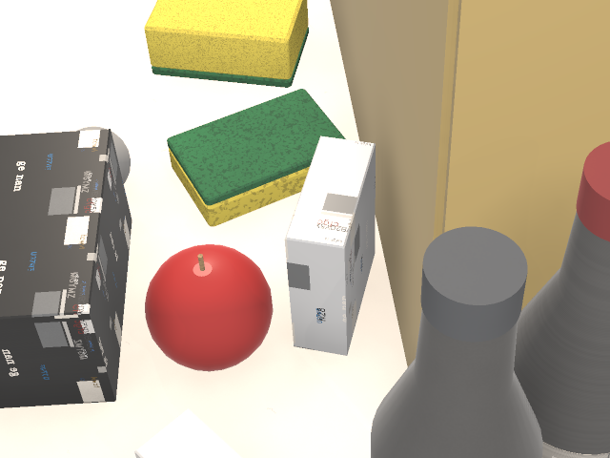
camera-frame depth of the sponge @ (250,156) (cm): 65
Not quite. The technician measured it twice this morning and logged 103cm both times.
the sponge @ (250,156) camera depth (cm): 103
